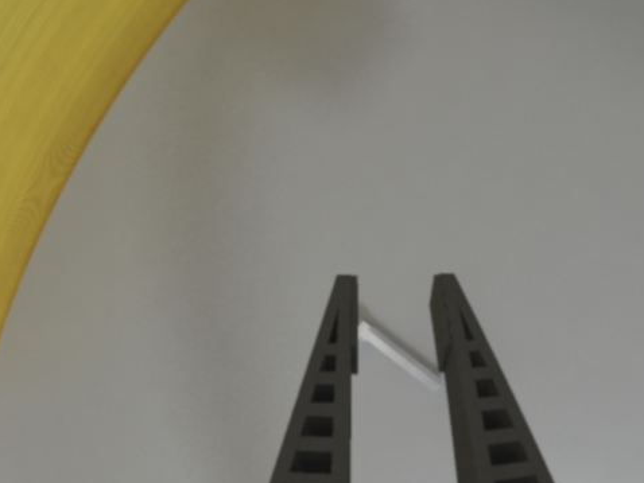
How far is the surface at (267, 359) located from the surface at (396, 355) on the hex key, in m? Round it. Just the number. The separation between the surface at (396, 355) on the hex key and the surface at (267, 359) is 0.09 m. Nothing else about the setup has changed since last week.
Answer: 0.09
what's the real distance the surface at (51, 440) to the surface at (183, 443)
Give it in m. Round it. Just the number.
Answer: 0.19
